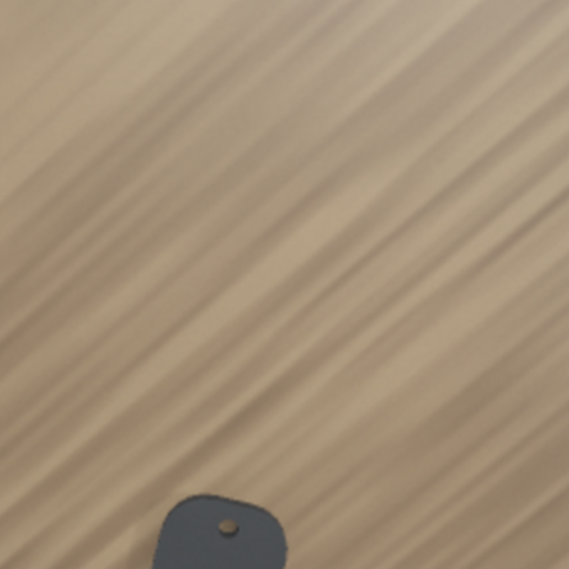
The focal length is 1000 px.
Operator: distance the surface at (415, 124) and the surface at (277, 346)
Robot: 5 cm
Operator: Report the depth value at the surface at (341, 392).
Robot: 20 cm
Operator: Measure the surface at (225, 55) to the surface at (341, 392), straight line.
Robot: 6.8 cm
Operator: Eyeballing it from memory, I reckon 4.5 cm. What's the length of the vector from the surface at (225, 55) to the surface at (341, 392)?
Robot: 6.8 cm
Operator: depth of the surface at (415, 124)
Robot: 19.6 cm
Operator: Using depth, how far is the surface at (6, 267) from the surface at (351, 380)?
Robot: 7.1 cm
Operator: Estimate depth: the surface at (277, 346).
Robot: 19.8 cm
